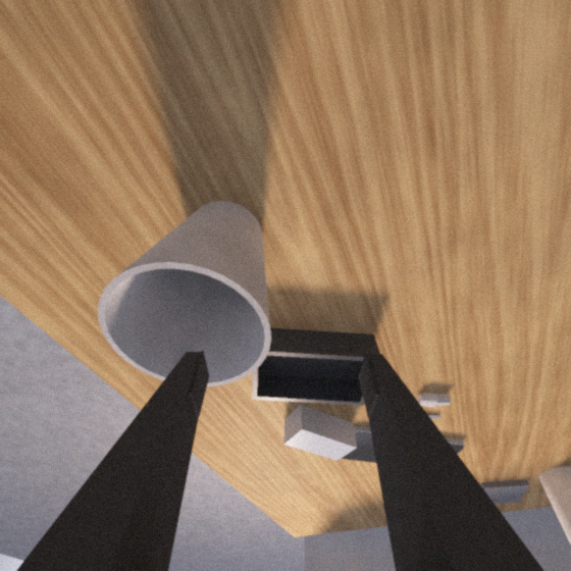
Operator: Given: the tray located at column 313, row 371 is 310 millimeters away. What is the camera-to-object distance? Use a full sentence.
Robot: Seen from the camera, the tray located at column 313, row 371 lies at a depth of 310 millimeters.
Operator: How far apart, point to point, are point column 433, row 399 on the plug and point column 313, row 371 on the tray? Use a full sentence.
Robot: Between point column 433, row 399 on the plug and point column 313, row 371 on the tray, the distance is 138 millimeters.
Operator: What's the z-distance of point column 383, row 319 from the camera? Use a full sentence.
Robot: The camera sees point column 383, row 319 at a depth of 271 millimeters.
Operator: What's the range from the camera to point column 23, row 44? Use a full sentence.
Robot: The depth at point column 23, row 44 is 160 millimeters.
